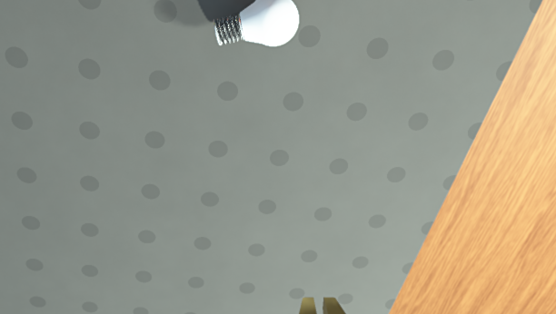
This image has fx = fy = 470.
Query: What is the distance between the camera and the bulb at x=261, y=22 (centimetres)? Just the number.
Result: 28.3
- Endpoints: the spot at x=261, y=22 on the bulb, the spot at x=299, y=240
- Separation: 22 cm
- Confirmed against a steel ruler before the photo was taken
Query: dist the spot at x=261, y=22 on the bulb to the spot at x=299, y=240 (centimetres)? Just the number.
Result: 22
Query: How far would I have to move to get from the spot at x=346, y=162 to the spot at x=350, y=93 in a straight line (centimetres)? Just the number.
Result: 6.3
